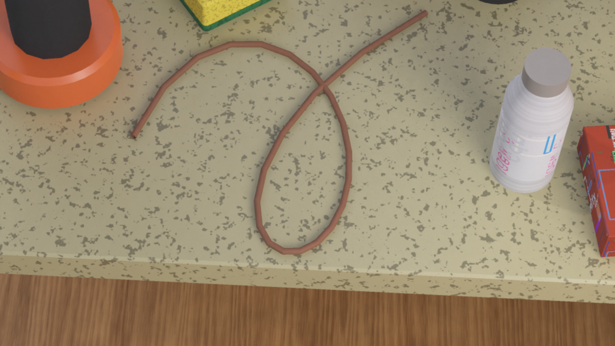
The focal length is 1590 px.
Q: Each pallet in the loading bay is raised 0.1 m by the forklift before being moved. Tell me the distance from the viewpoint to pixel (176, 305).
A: approx. 1.864 m
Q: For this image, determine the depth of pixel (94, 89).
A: approx. 1.114 m
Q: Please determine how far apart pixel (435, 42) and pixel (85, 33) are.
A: approx. 0.255 m
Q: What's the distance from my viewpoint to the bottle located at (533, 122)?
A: approx. 1.025 m
